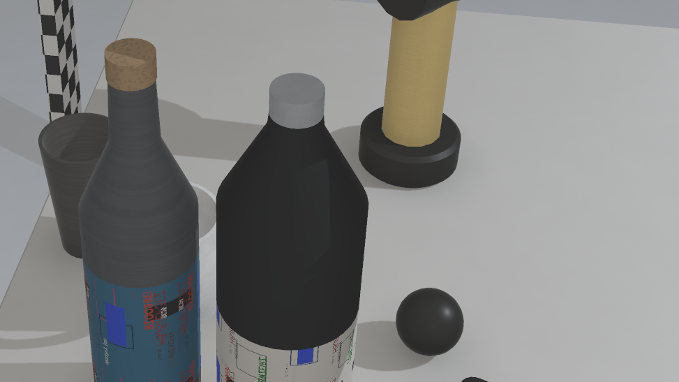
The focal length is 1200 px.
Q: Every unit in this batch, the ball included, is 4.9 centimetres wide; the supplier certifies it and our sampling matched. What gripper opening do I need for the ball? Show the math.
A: Physical size = 4.9 cm (from the question)
There's nothing to calculate: the width is 4.9 cm.
